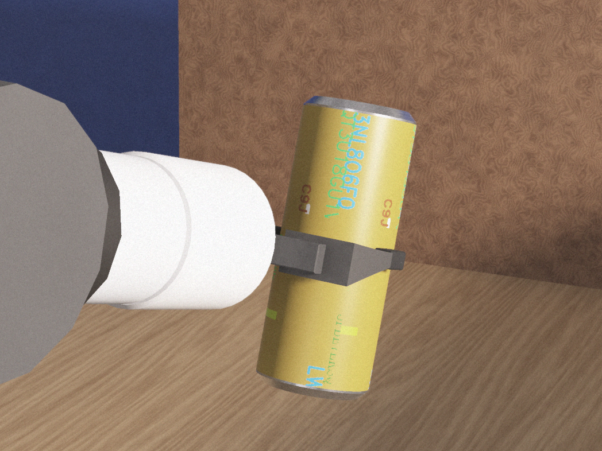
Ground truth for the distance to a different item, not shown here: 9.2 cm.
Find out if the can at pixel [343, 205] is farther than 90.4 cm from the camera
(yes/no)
No
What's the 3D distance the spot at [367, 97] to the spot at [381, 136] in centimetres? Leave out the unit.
120.8
